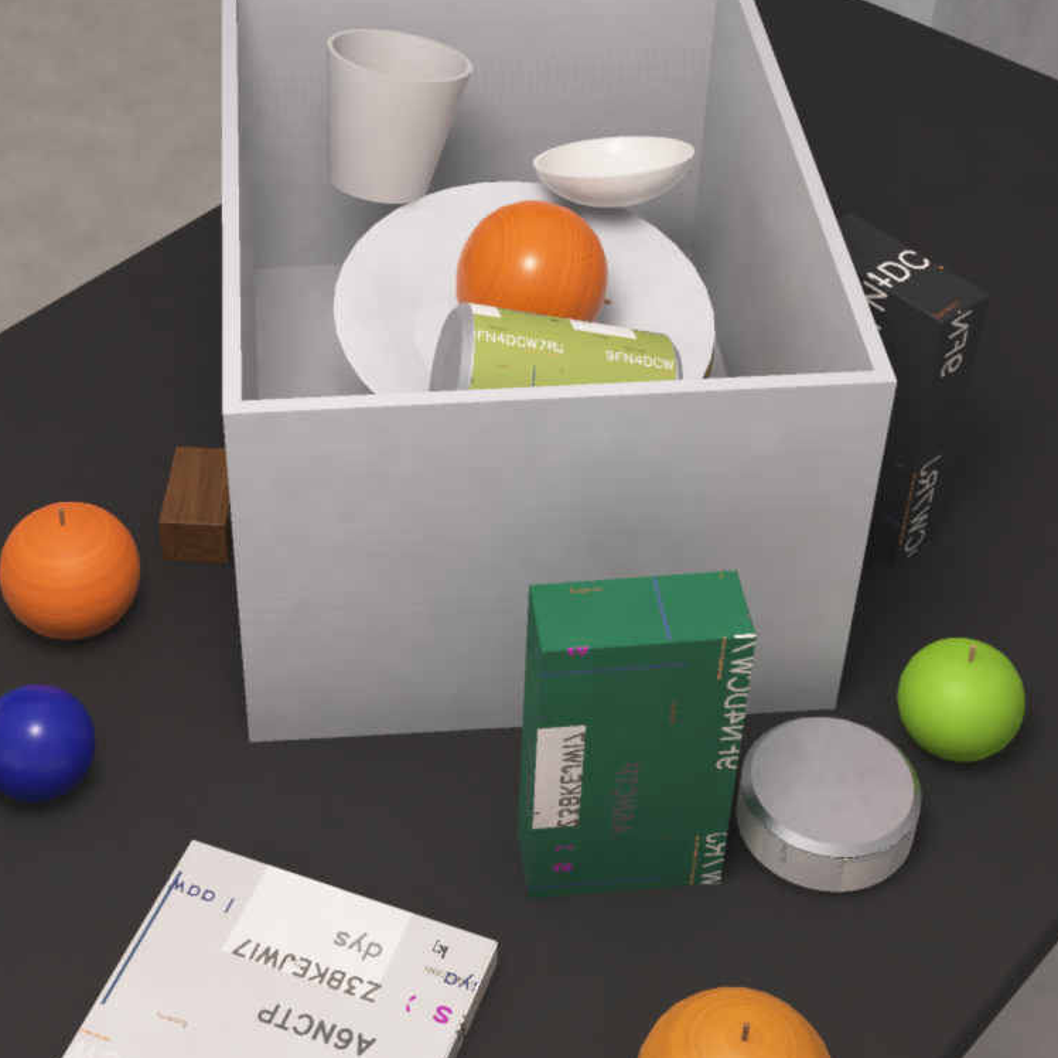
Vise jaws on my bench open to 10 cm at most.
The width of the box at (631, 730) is 10 cm.
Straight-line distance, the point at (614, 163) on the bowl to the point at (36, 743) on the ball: 47 cm.
